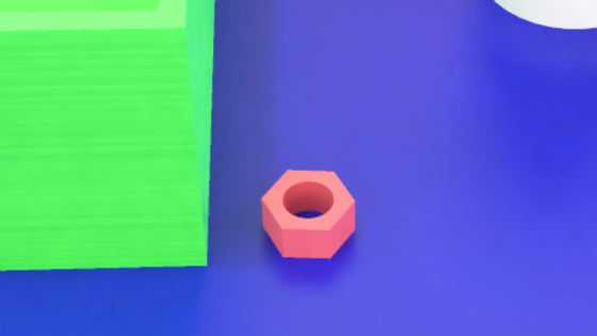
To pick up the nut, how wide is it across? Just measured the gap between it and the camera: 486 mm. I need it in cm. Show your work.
Distance from the camera ~ 48.6 cm, as given
Edges: (262, 214), (354, 214)
Apparent size = 354 - 262 = 92 px
Focal length ~ 2040 px
Actual size = distance from the camera * apparent size / focal length = 48.6 * 92 / 2040 = 2.2 cm
